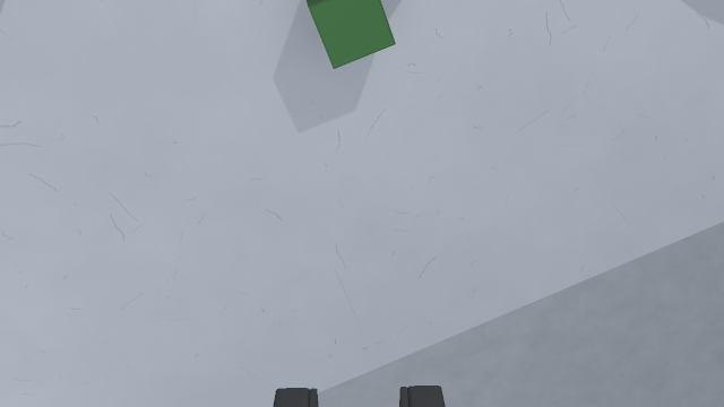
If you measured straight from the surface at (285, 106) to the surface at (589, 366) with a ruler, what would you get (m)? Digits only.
1.385
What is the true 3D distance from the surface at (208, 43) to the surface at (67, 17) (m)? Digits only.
0.062
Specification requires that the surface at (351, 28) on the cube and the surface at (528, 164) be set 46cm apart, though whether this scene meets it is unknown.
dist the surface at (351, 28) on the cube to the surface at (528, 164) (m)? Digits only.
0.137
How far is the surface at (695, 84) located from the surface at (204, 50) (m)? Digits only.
0.256
